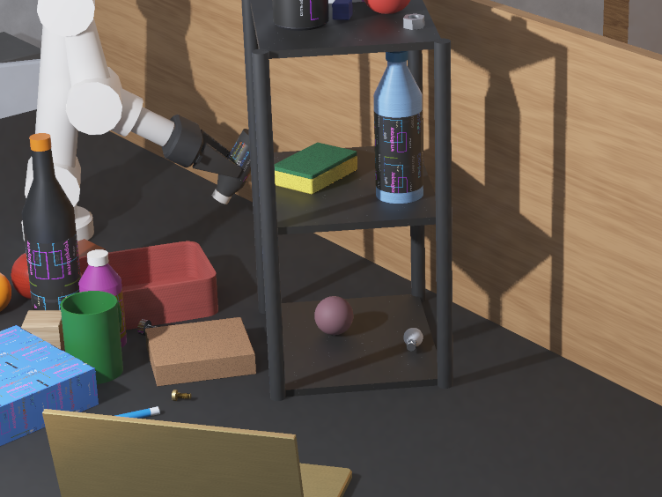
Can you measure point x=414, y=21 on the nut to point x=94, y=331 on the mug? approx. 2 ft
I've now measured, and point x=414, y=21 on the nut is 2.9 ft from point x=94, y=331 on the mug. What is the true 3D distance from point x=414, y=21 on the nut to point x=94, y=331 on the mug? 2.9 ft
